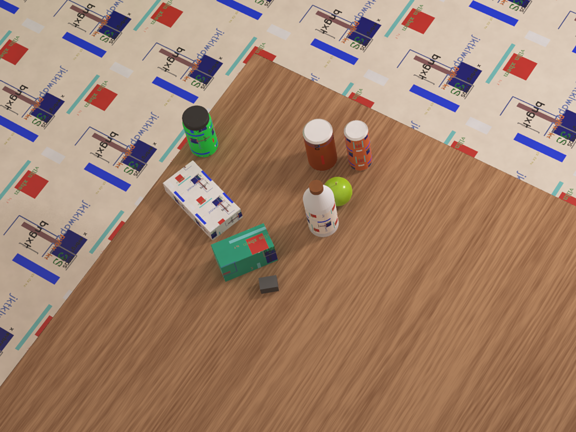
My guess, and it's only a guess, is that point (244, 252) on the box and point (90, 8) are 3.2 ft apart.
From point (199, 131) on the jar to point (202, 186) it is 0.4 ft.
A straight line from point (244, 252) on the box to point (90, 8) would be 4.9 ft long.
